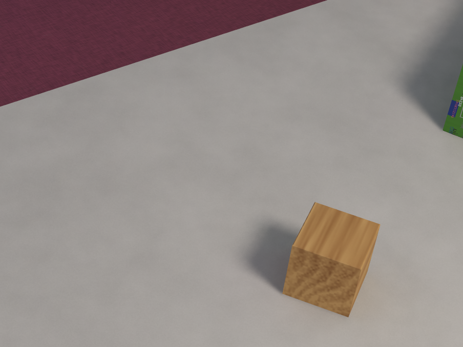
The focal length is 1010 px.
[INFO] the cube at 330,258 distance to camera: 53.5 cm
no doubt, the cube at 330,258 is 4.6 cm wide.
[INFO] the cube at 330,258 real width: 4.6 cm
